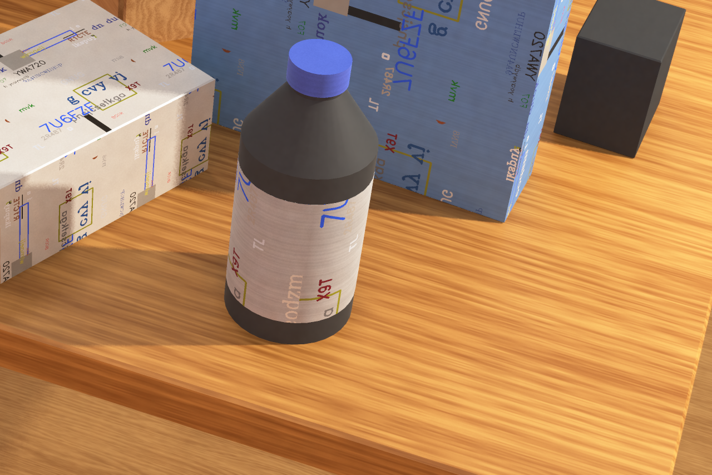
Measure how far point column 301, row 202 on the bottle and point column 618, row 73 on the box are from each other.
0.275 metres
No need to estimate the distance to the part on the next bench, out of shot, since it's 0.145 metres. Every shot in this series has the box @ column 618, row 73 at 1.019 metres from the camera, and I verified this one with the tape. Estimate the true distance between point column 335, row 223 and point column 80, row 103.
0.167 metres
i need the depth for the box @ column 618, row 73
1.019 metres
